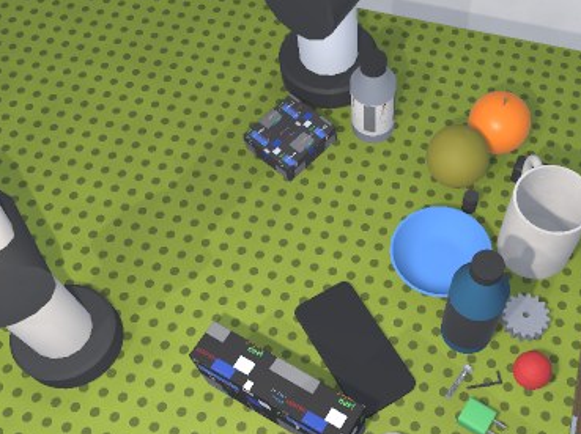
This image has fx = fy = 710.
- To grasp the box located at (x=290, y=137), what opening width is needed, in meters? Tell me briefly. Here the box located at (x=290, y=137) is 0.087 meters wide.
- 0.087 meters, going by the figure you gave.
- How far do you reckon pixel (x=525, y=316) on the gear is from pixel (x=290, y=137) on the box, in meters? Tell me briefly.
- 0.344 meters
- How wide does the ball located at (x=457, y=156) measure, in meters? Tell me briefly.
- 0.069 meters
